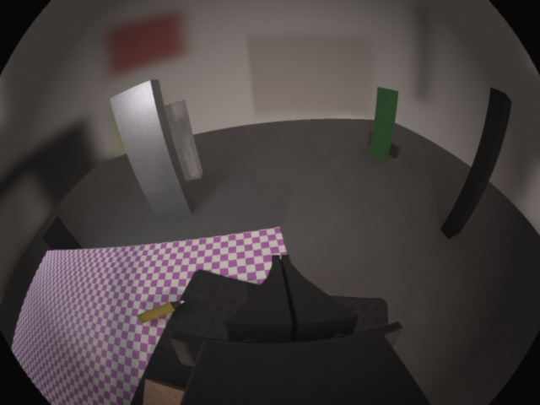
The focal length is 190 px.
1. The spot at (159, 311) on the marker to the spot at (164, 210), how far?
approx. 1509 millimeters
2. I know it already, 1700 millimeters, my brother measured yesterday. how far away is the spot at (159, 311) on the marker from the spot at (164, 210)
1700 millimeters
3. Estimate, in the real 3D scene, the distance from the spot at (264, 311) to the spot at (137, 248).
approx. 545 millimeters
